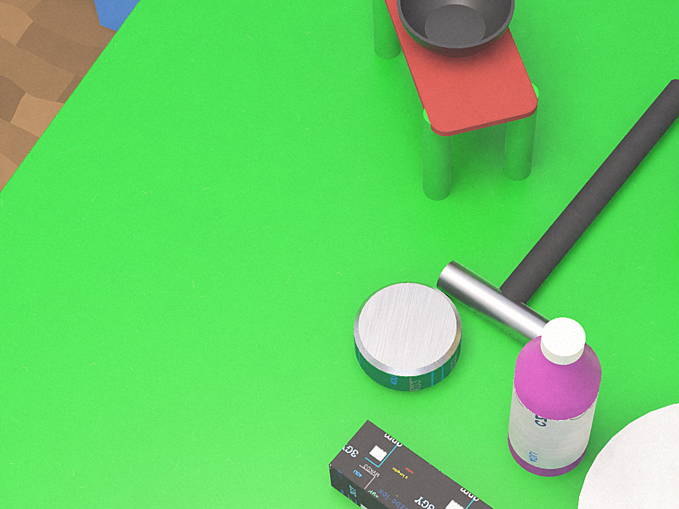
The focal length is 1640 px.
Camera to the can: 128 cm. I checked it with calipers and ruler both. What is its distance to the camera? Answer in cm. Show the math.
Depth = 128.0 cm (given)
There's nothing to calculate: the depth is 128.0 cm.
